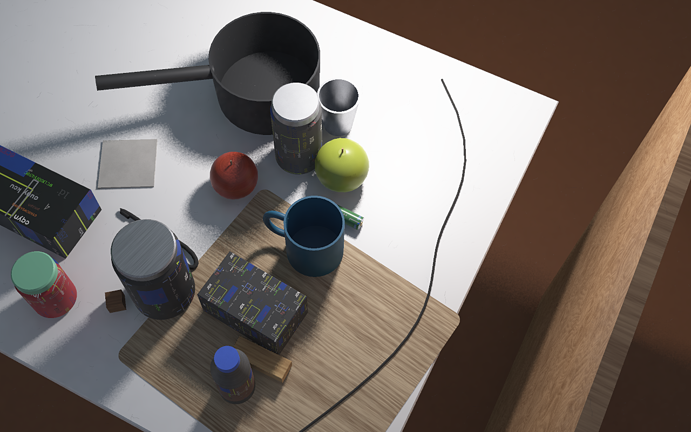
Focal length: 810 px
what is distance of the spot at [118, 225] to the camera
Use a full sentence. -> The distance from the camera to the spot at [118, 225] is 47.3 inches.
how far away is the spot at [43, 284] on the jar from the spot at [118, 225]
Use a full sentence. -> Measured point to point, the spot at [43, 284] on the jar and the spot at [118, 225] are 7 inches apart.
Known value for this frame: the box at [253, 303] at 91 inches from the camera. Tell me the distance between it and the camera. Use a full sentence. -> The range from the camera to the box at [253, 303] is 91 inches.
